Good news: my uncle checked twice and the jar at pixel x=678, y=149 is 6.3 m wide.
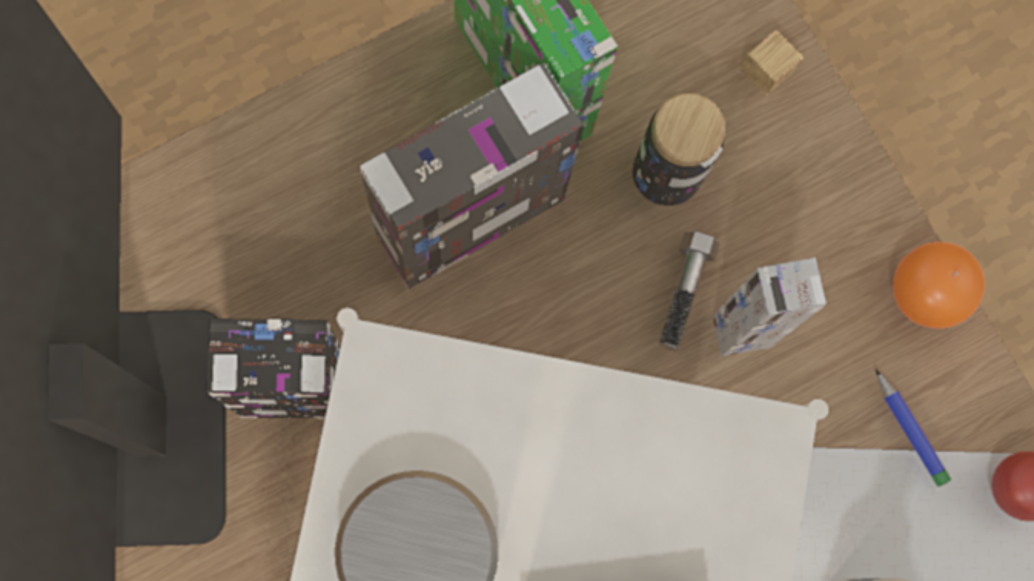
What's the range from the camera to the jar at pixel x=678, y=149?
Roughly 113.1 centimeters.
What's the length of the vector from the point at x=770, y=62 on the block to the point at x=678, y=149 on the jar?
Roughly 18.5 centimeters.
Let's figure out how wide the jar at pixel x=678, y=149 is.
6.3 m can't be right. It looks like about 6.3 centimeters.
